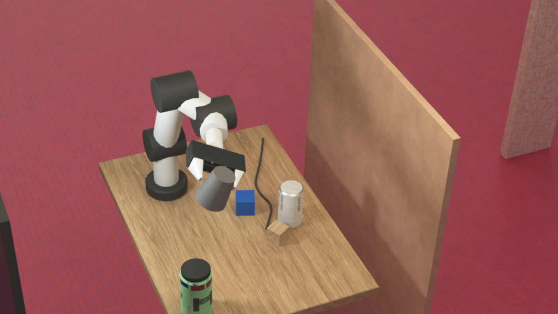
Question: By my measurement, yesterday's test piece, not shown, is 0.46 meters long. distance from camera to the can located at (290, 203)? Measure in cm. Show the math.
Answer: Actual size ≈ 13.3 cm
Edges: (289, 228), (291, 180)
Size in the image = sqrt((291 - 289)^2 + (228 - 180)^2) = 48 px
Focal length ≈ 1040 px
Depth = focal length * actual size / size in the image = 1040 * 13.3 / 48 = 288.2 cm
